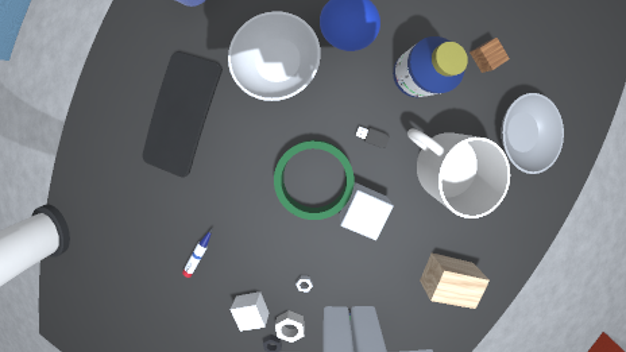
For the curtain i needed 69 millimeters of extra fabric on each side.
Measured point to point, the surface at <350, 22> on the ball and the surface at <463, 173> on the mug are 231 millimeters apart.
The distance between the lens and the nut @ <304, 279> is 409 millimeters.
